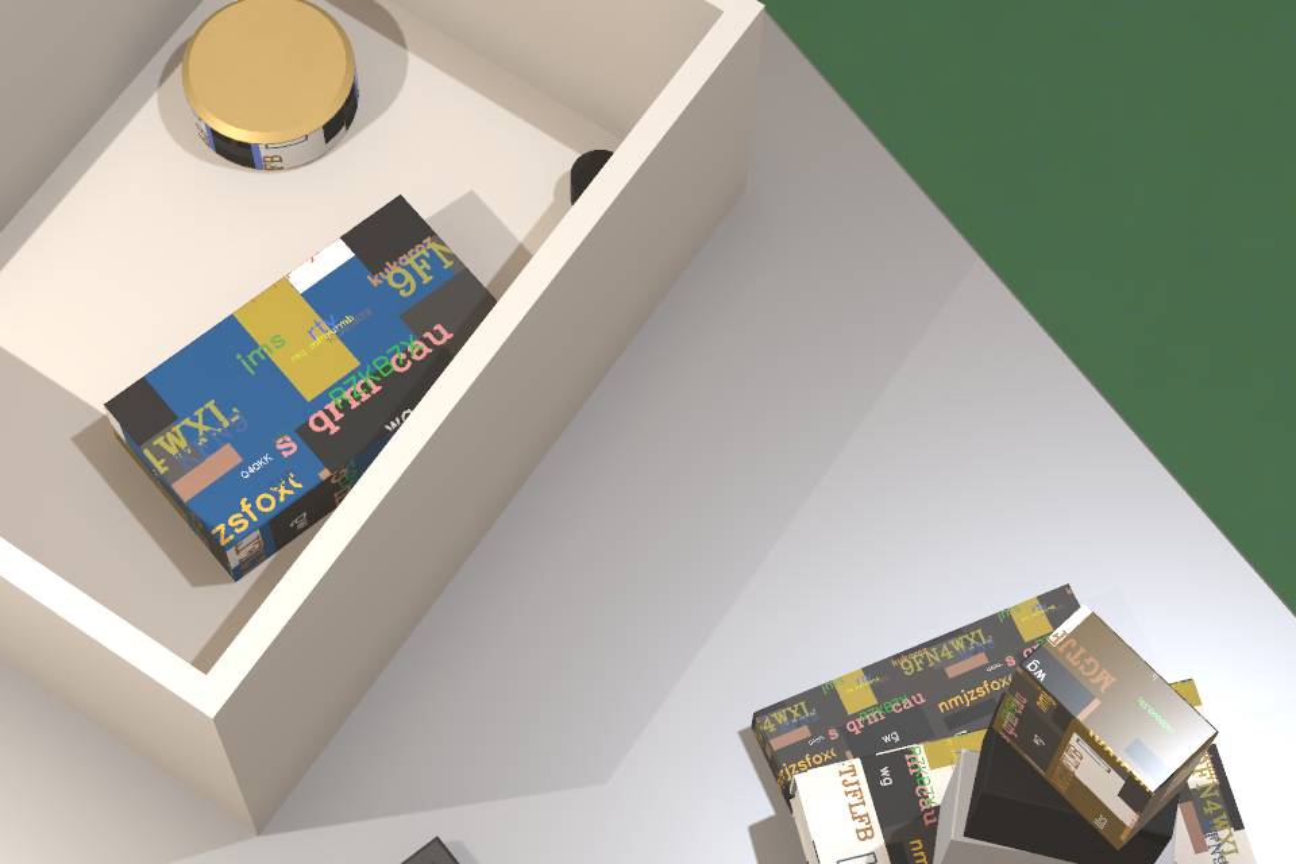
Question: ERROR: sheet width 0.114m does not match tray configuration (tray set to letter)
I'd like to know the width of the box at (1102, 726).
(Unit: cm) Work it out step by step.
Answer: Depth ≈ 103.9 cm
Endpoints: (1030, 655), (1173, 796)
Size in the image = √((1173 − 1030)² + (796 − 655)²) = 201 px
Focal length ≈ 2860 px
True size = depth × size in the image ÷ focal length = 103.9 × 201 ÷ 2860 = 7.3 cm
